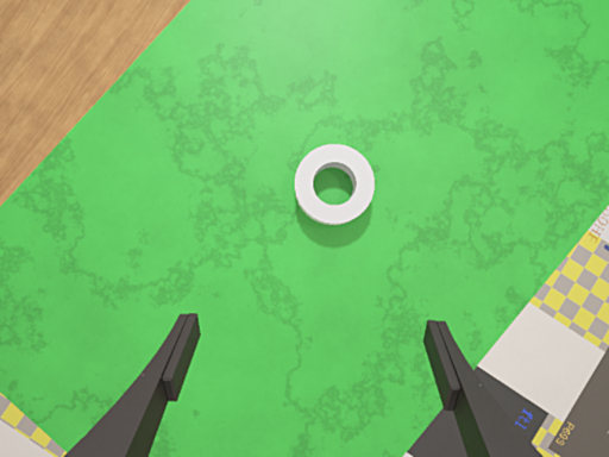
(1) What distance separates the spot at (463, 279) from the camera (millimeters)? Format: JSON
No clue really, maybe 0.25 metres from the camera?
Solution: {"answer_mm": 308}
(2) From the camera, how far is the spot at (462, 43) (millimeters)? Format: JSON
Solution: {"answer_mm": 319}
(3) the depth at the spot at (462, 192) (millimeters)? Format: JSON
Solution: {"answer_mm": 312}
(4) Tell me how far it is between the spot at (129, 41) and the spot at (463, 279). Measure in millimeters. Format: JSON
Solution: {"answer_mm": 1130}
